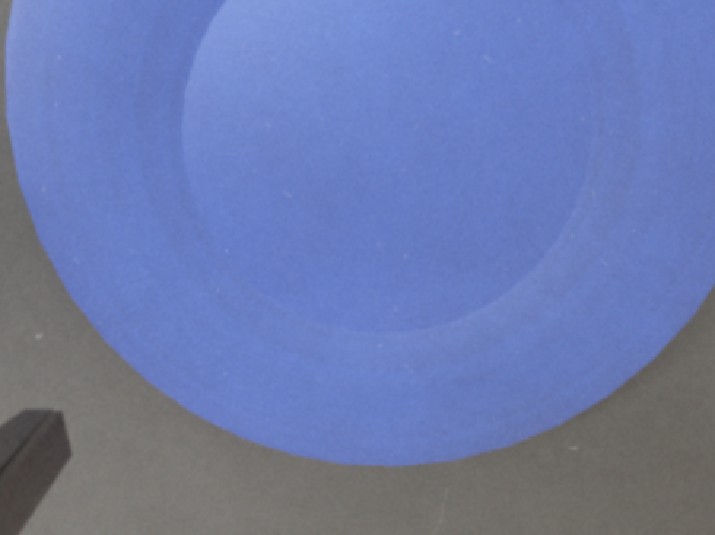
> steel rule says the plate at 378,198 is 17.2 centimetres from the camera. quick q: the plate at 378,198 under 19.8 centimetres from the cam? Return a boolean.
True
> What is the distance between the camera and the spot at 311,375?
18.7 centimetres
